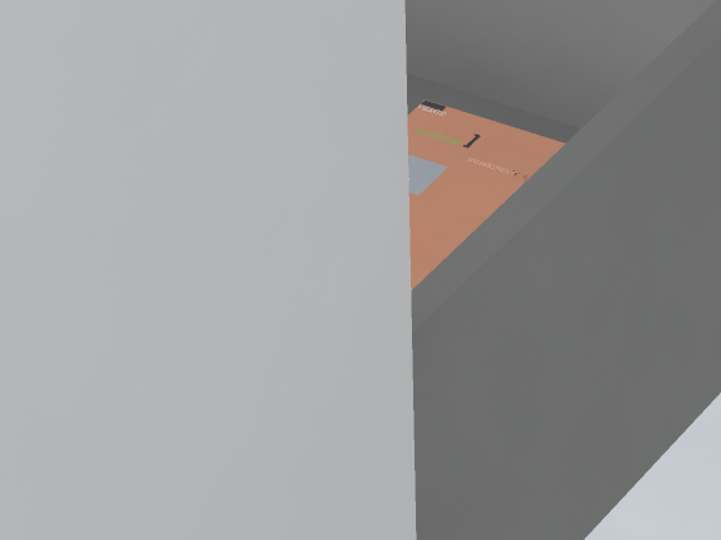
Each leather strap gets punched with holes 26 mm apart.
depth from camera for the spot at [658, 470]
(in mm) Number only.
3053
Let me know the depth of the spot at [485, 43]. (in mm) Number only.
1220
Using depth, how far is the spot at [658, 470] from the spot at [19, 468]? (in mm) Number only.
2243
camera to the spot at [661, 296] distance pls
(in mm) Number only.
1081
